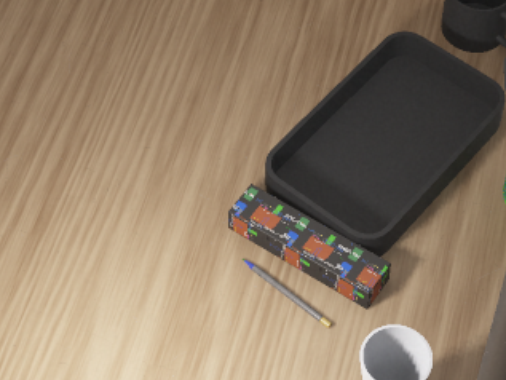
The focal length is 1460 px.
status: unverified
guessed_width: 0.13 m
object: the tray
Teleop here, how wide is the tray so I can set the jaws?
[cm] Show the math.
Distance ≈ 175.3 cm
Opposite edges: (331, 91), (440, 191)
Size in pixels = sqrt((440 - 331)^2 + (191 - 91)^2) = 148 px
Real size = distance * size in pixels / focal length = 175.3 * 148 / 1460 = 17.8 cm
